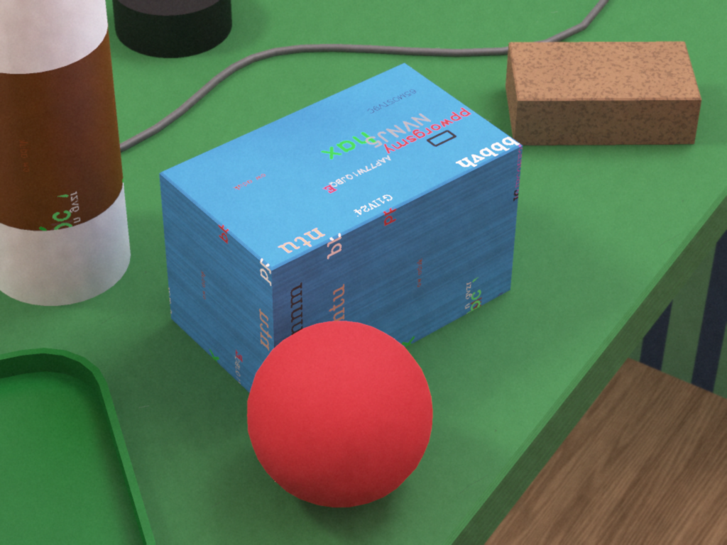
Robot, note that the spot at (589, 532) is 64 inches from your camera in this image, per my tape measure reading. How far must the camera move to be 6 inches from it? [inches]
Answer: 58
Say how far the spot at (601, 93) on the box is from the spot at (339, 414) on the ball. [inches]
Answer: 11.3
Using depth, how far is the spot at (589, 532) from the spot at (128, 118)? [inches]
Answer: 33.7
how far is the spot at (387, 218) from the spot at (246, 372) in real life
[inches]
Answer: 3.6
